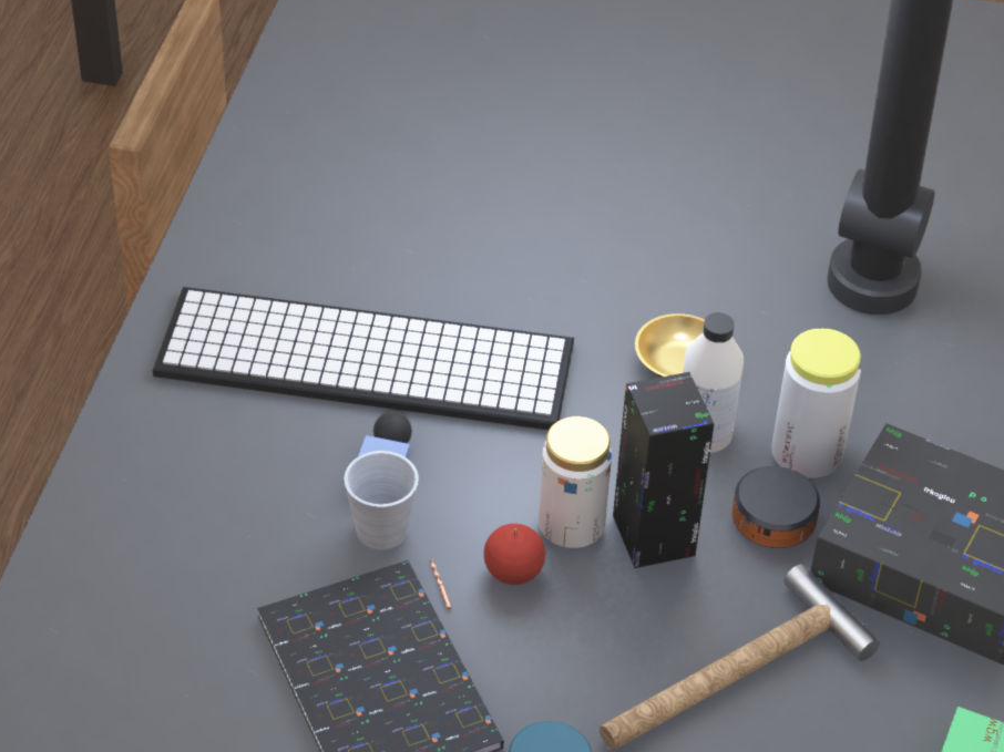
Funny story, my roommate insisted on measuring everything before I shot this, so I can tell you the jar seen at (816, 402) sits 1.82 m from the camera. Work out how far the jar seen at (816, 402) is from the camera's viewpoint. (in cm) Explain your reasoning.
Depth: about 182.0 cm (from the question)
There's nothing to calculate: the depth is 182.0 cm.
